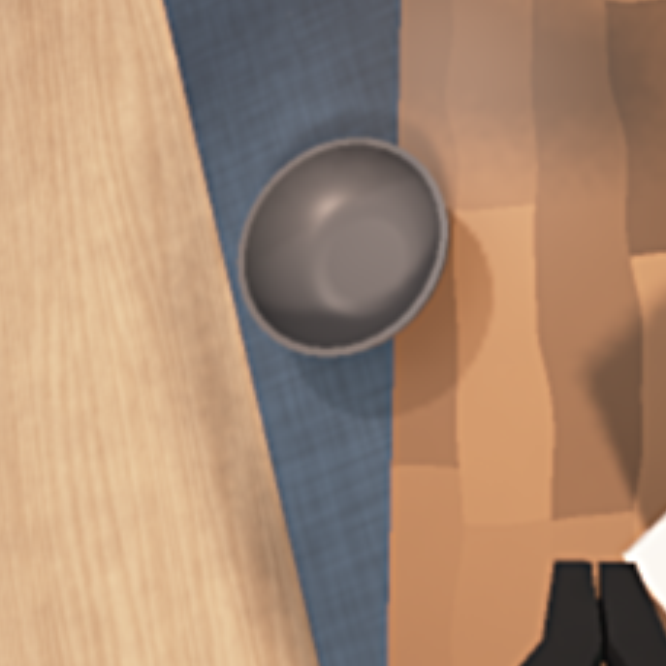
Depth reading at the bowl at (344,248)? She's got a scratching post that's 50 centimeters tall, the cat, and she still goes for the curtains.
38.5 centimeters
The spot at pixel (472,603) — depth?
33.7 centimeters
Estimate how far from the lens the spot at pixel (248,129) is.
42.8 centimeters
